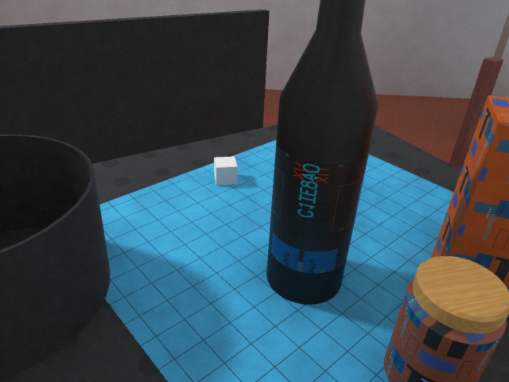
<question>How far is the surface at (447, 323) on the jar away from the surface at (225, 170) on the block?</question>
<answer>34.8 cm</answer>
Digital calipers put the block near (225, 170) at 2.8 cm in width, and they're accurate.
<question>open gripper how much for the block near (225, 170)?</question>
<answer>2.8 cm</answer>
